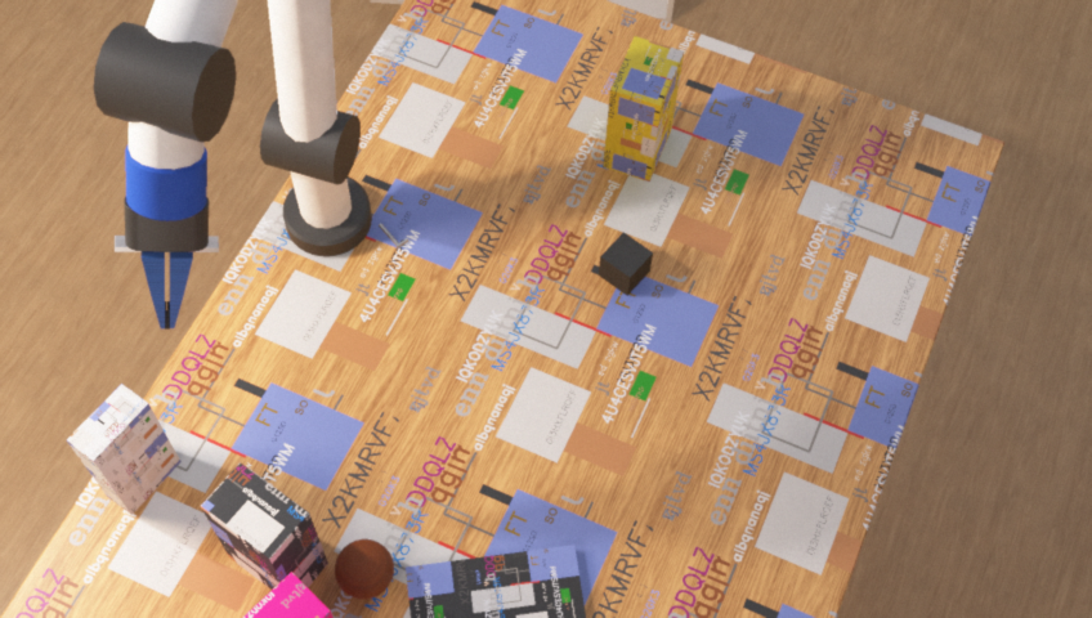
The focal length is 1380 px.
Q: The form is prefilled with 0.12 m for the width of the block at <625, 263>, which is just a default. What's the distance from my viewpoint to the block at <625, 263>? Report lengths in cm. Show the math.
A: Real span: about 5.9 cm
Edge pixels: (606, 250), (644, 277)
Span in pixels = sqrt((644 - 606)^2 + (277 - 250)^2) = 47 px
Distance from the camera = focal length * real span / span in pixels = 1380 * 5.9 / 47 = 173.2 cm
